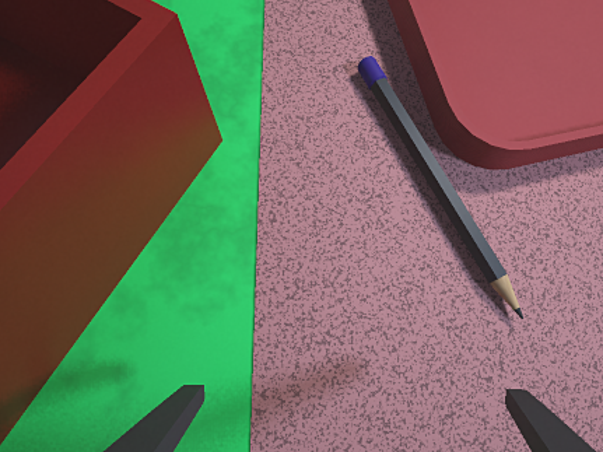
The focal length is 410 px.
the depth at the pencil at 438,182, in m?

~0.172 m

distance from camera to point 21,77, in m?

~0.196 m

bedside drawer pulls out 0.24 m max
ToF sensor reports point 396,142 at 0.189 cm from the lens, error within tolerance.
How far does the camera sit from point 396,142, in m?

Roughly 0.189 m. The 0.189 cm figure must have the wrong number or unit.

